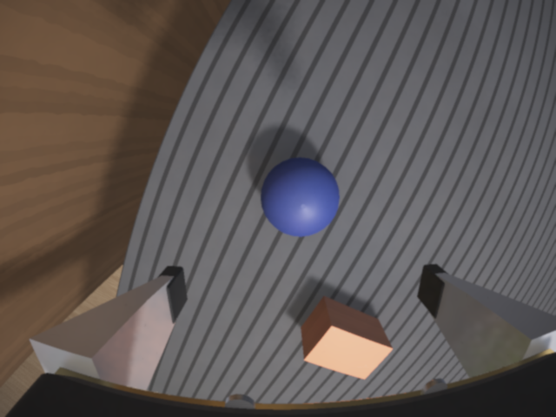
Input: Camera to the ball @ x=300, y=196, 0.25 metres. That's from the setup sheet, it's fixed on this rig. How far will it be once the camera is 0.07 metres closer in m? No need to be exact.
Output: 0.18
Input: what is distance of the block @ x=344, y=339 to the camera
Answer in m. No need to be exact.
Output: 0.3
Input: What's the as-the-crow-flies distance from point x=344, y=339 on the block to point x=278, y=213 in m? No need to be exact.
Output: 0.17
